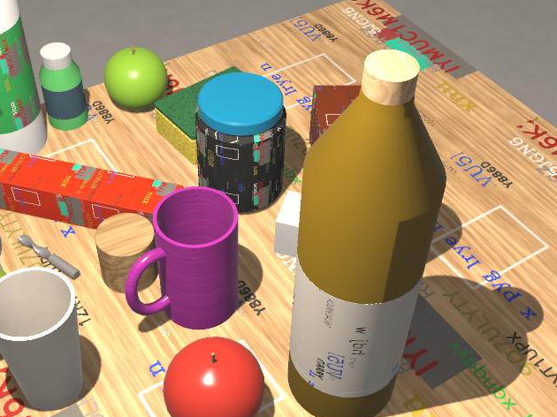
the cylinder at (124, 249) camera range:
0.679 meters.
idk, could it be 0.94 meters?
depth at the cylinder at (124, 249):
0.679 meters.
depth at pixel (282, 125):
0.733 meters.
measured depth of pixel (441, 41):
2.481 meters.
